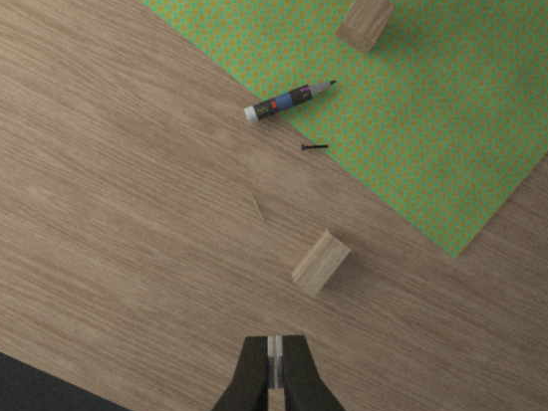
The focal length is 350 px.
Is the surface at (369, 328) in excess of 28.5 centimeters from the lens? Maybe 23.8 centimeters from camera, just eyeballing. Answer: Yep.
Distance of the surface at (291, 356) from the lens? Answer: 11.4 centimeters.
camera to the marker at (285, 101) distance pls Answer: 36.8 centimeters.
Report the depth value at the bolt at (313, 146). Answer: 38.7 centimeters.
